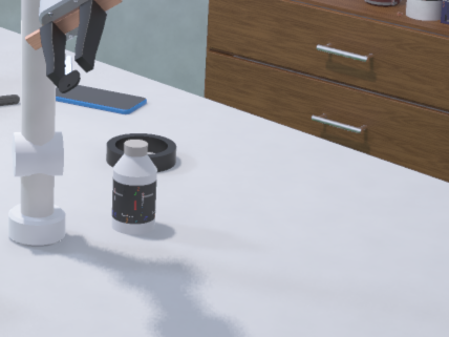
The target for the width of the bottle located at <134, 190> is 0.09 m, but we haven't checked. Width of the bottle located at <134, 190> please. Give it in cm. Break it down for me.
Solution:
Distance ≈ 221.2 cm
Edges: (112, 186), (155, 188)
Span in the image = √((155 − 112)² + (188 − 186)²) = 43 px
Focal length ≈ 1720 px
Physical span = distance × span in the image ÷ focal length = 221.2 × 43 ÷ 1720 = 5.5 cm
